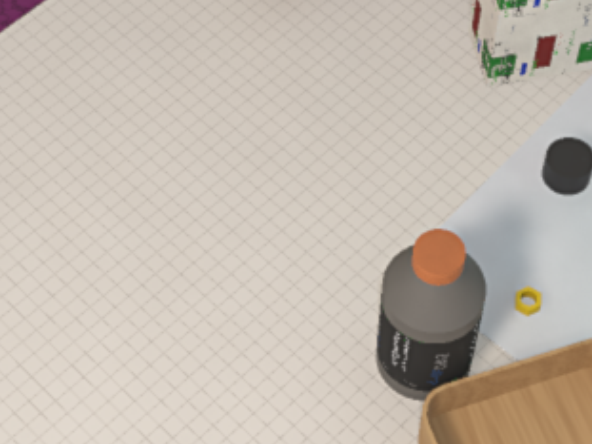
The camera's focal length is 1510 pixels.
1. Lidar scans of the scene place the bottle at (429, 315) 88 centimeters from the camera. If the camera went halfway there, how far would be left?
44 centimeters
